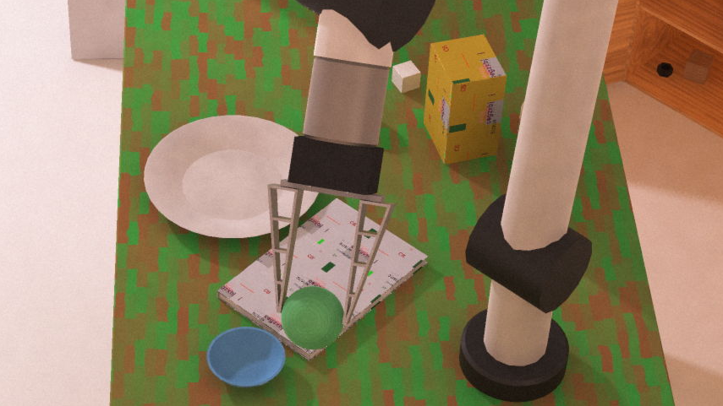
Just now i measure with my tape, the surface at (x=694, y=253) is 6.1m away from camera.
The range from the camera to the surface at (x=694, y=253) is 6.1m.
